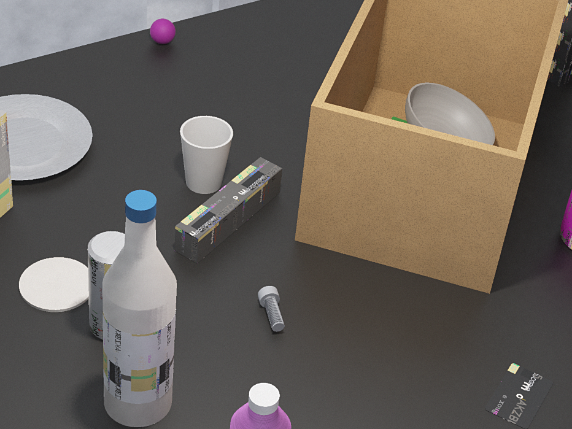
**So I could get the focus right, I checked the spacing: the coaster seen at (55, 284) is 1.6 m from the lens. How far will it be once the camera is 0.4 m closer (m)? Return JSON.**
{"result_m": 1.2}

